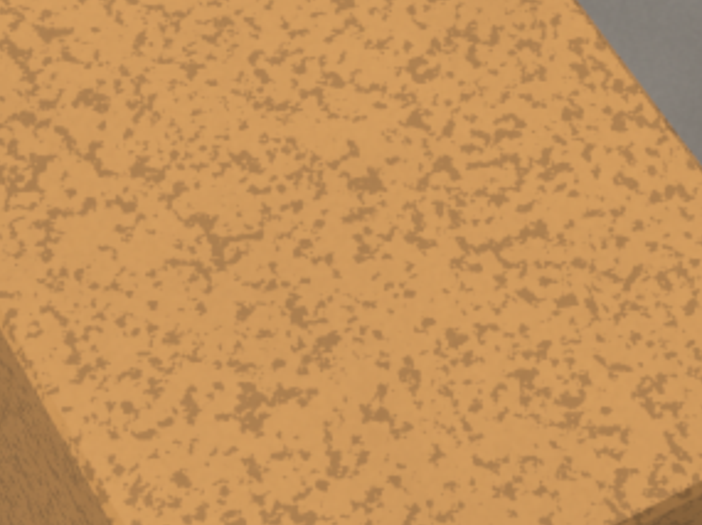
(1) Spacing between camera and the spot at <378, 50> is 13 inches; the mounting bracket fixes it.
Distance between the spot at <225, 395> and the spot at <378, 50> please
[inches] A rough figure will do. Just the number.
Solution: 2
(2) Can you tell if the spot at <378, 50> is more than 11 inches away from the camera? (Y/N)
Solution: Y
